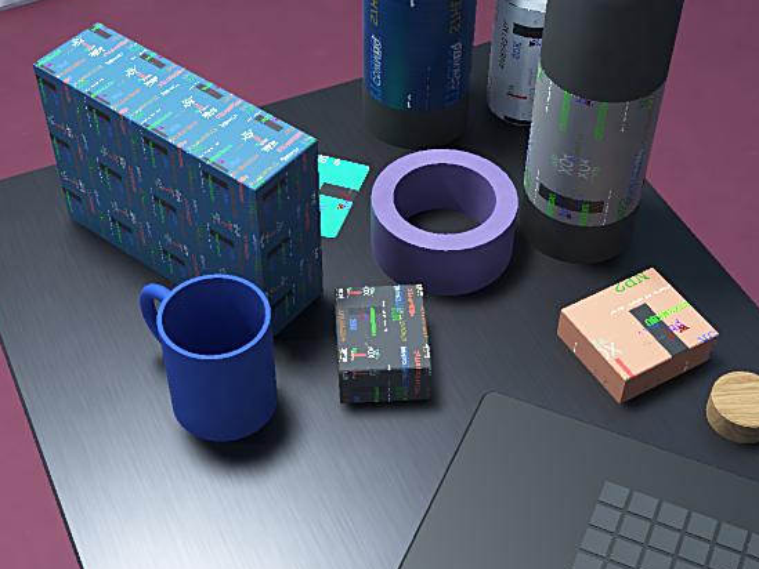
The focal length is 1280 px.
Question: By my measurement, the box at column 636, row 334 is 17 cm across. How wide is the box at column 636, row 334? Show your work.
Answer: Physical size = 17.0 cm (as stated)
Answer: 17.0 cm
